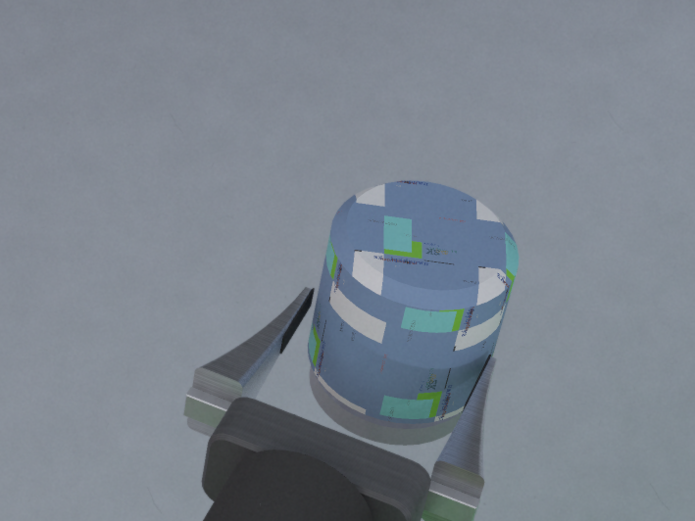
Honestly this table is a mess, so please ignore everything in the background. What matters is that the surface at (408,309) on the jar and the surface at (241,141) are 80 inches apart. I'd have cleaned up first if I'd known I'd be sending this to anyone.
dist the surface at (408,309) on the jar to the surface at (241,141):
80 inches
